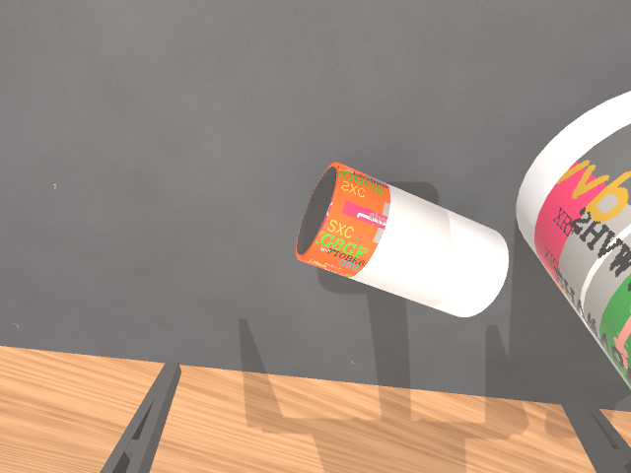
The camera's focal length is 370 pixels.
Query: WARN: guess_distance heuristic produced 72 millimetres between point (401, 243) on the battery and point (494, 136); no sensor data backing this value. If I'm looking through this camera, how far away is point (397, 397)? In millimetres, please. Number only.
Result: 213
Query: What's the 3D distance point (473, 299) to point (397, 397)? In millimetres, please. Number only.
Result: 122
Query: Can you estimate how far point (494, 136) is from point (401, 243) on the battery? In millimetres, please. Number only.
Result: 48
